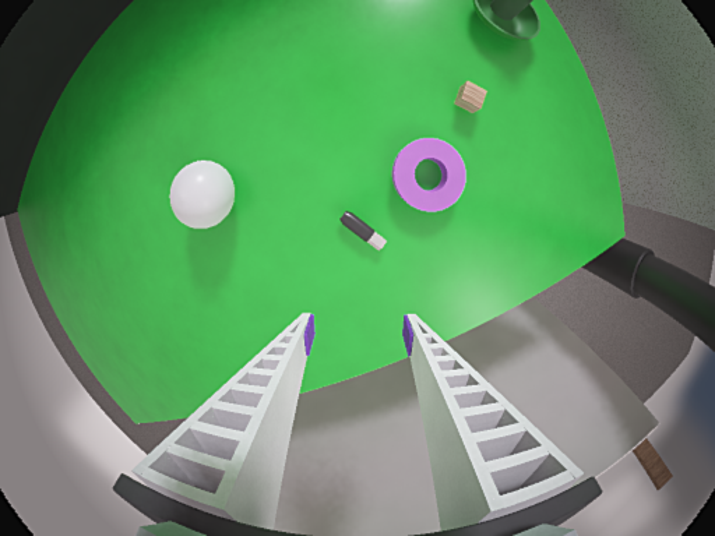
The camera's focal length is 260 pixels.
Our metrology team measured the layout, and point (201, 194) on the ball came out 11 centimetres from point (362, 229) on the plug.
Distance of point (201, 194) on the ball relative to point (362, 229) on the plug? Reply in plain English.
I get 11 centimetres.
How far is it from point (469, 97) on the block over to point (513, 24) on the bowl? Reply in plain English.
10 centimetres
